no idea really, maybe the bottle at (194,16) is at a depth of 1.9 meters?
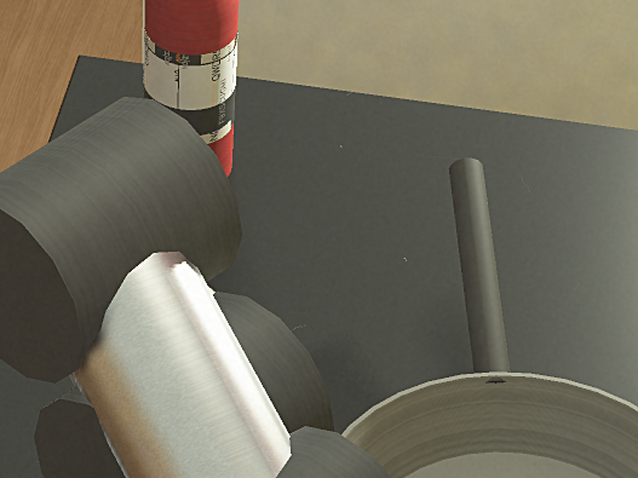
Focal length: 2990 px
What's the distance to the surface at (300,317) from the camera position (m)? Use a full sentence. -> The camera sees the surface at (300,317) at a depth of 1.89 meters.
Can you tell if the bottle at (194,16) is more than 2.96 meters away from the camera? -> nope
